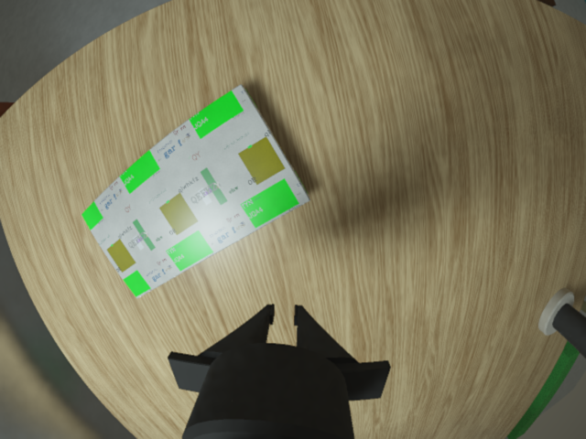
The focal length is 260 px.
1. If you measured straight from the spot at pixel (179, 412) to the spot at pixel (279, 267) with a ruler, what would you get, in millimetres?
336
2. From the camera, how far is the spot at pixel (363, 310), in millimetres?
260
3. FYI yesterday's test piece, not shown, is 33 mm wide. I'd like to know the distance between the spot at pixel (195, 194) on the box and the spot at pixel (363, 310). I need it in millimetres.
202
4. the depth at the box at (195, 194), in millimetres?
201
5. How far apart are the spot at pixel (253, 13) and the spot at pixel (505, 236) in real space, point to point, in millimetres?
356
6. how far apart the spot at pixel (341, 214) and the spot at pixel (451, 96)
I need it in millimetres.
159
